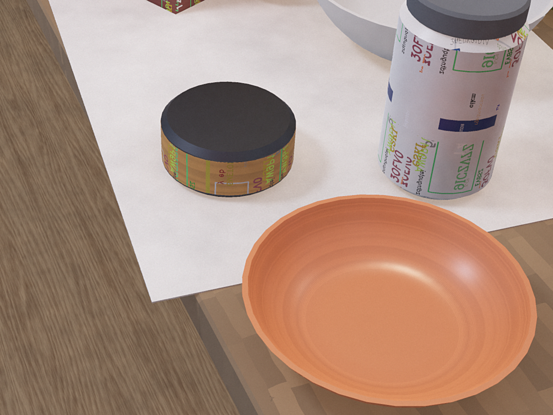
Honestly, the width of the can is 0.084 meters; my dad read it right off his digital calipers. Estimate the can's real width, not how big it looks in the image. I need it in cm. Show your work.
True span = 8.4 cm (from the question)
So the width is 8.4 cm.
